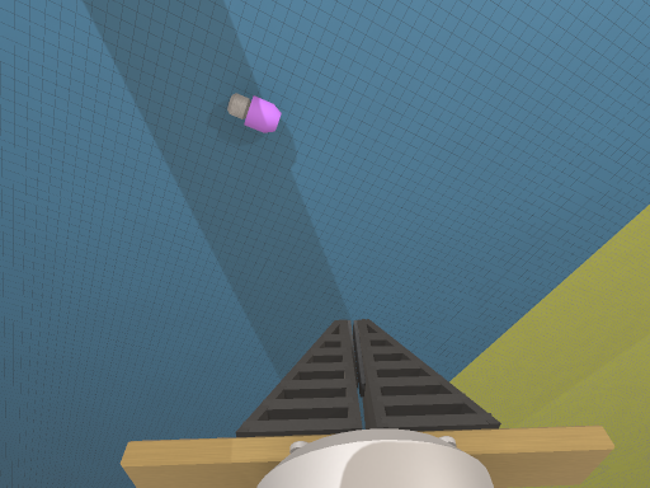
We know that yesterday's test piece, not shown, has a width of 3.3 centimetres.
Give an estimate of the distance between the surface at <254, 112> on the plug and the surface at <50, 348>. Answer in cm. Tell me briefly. Approximately 38.4 centimetres.
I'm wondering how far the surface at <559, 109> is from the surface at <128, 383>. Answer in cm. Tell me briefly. Roughly 54.5 centimetres in a straight line.
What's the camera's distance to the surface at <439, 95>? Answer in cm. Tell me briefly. 28.2 centimetres from the camera.
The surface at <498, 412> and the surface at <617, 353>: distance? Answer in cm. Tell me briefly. Around 64.6 centimetres, point to point.
